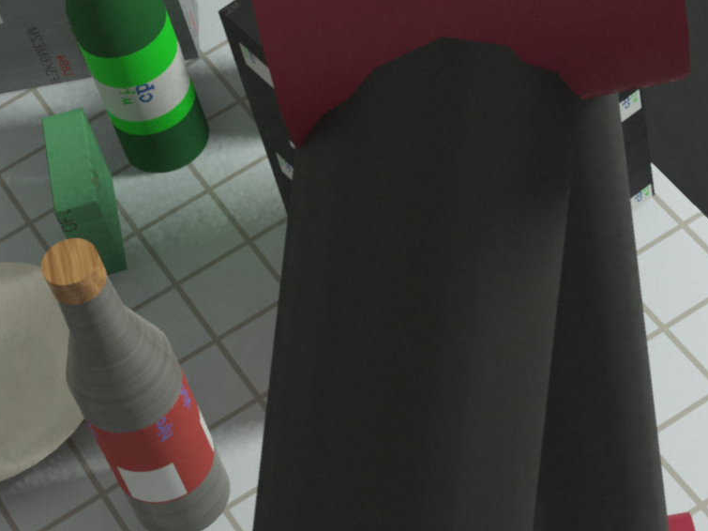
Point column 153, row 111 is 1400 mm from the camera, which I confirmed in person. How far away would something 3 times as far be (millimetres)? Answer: 4200 mm
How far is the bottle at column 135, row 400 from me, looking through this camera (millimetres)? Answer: 1158 mm
